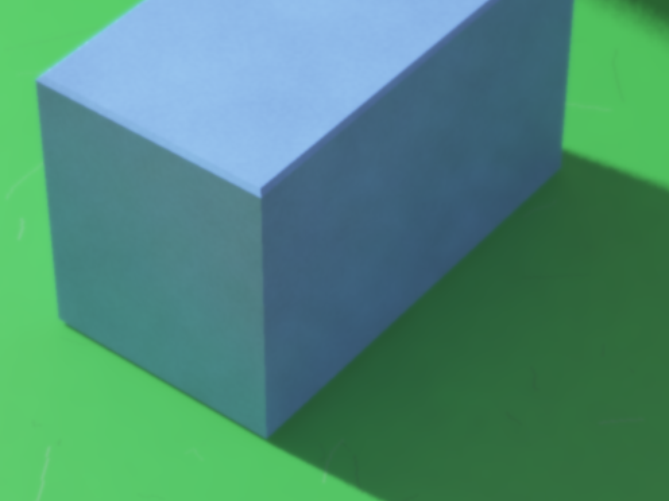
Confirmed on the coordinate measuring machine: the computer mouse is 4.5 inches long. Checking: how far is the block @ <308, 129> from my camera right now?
About 14.6 inches
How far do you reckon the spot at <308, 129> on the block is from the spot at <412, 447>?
About 2.2 inches
